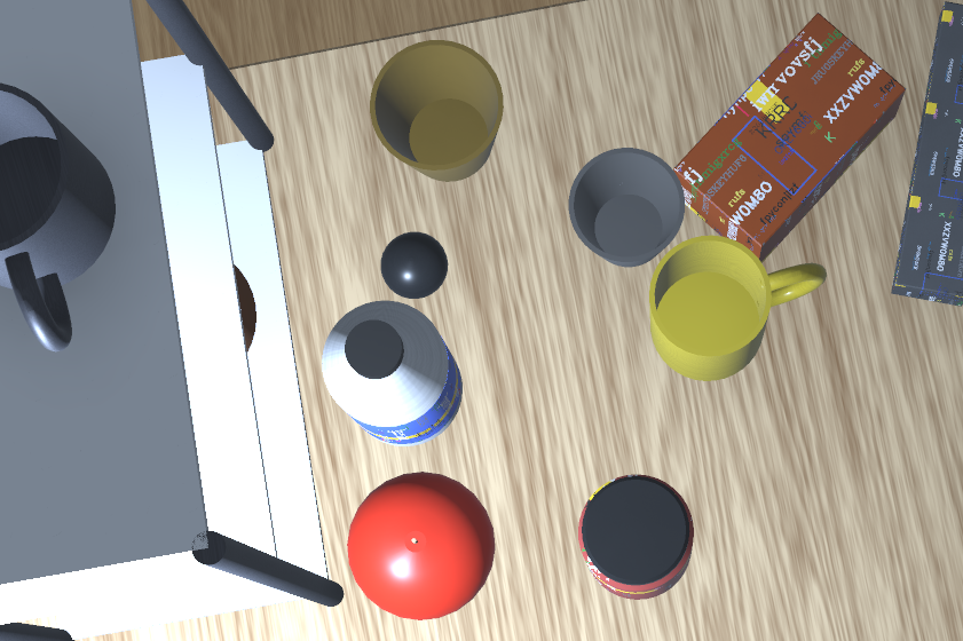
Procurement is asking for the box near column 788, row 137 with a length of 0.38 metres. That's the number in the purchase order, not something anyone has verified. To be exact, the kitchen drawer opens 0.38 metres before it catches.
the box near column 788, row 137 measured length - 0.13 metres.
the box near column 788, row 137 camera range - 1.59 metres.
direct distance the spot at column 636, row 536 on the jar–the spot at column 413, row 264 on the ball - 0.23 metres.
